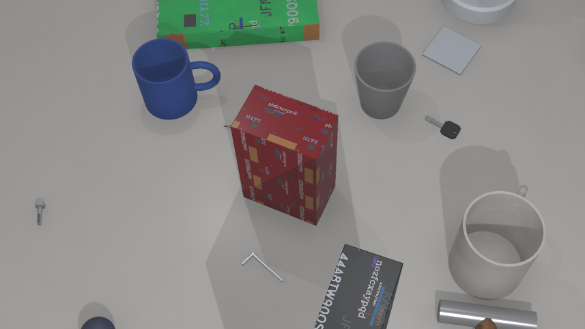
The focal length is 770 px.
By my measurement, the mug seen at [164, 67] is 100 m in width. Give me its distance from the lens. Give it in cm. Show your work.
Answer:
100 m can't be right, so I'll go by the picture.
Actual size: about 10.3 cm
Edge pixels: (139, 47), (195, 102)
Size in pixels = sqrt((195 - 139)^2 + (102 - 47)^2) = 78 px
Depth = focal length * actual size / size in pixels = 770 * 10.3 / 78 = 101.7 cm
